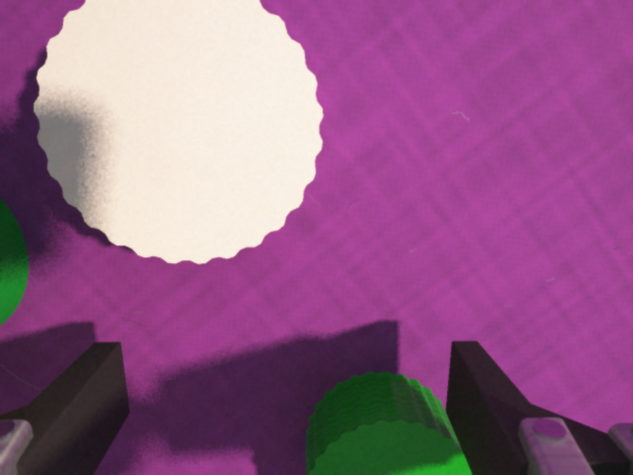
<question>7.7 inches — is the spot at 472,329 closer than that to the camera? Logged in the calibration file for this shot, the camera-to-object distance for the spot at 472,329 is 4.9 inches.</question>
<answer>Yes</answer>
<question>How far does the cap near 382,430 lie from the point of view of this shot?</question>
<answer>~4.2 inches</answer>
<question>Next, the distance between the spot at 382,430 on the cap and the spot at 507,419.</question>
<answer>~1.4 inches</answer>
